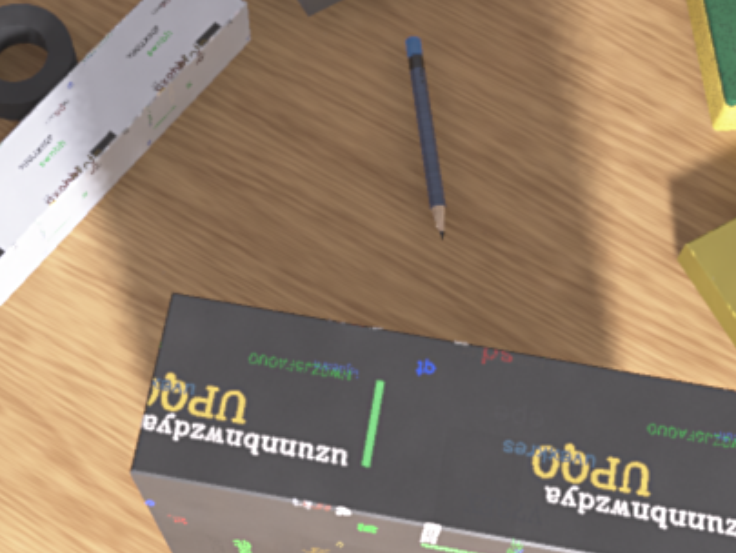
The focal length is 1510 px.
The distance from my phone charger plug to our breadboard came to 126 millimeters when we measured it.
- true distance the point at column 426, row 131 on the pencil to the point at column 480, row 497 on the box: 364 millimeters
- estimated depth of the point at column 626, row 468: 411 millimeters
